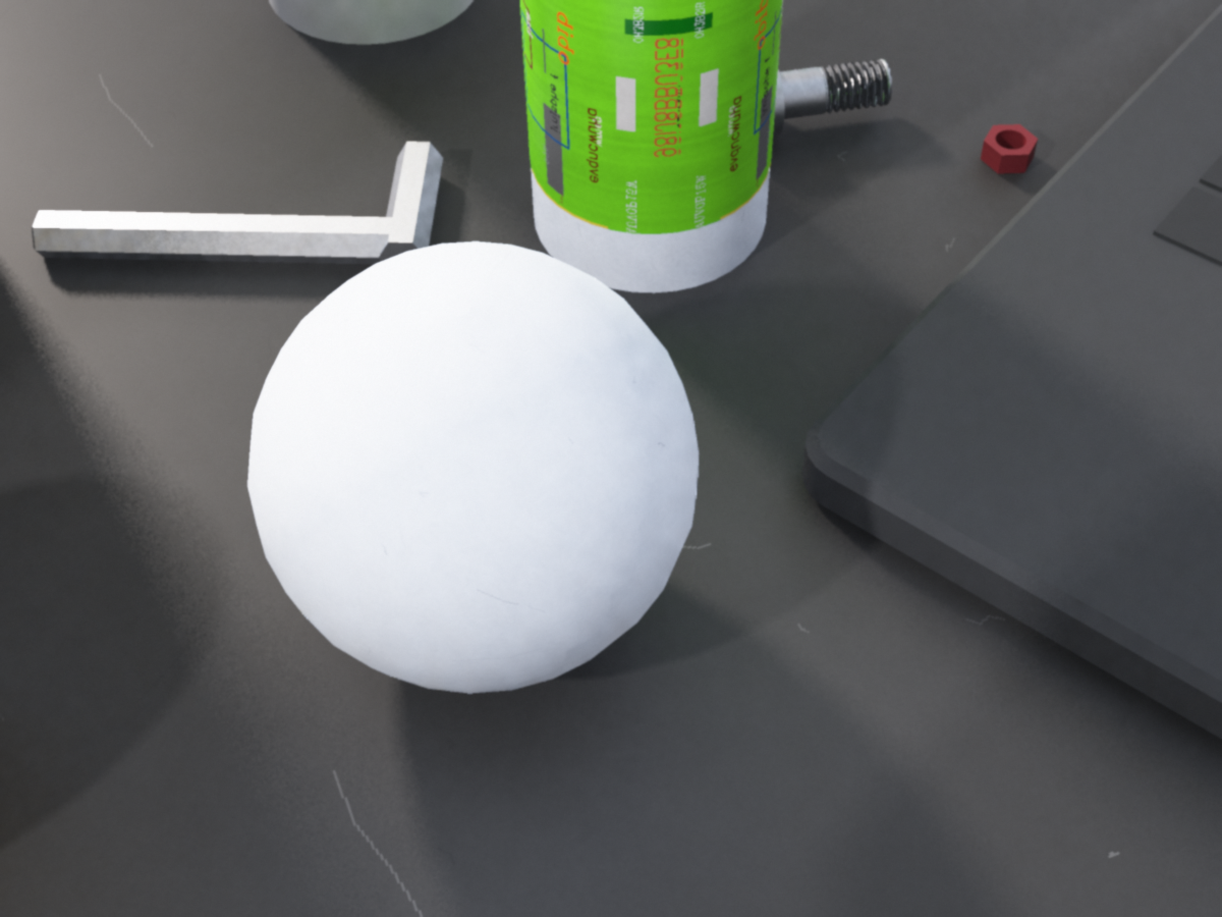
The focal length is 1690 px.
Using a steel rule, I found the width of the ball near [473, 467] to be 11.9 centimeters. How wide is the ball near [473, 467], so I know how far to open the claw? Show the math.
Real span ≈ 11.9 cm (given)
So the width is 11.9 cm.
